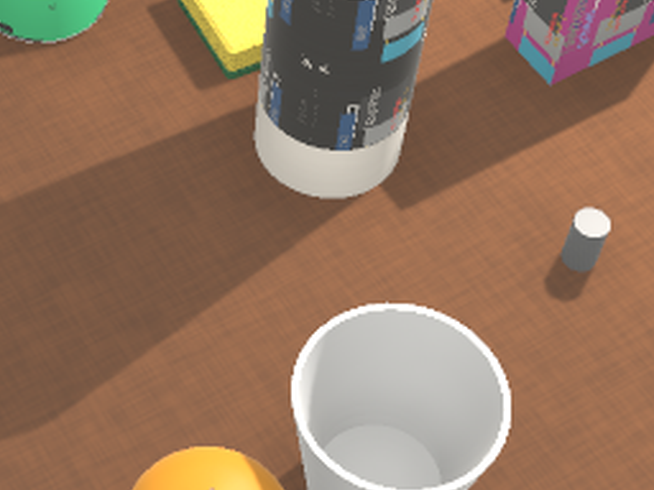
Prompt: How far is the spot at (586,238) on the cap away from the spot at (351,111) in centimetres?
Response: 12.9 centimetres

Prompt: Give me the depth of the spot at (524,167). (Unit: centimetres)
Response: 85.6 centimetres

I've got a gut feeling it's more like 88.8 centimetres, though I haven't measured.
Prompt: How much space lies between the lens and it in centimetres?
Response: 85.6 centimetres

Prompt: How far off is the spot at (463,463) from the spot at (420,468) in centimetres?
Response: 3.5 centimetres

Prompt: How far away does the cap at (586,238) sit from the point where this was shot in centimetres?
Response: 80 centimetres

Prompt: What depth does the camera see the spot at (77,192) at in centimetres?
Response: 82.1 centimetres

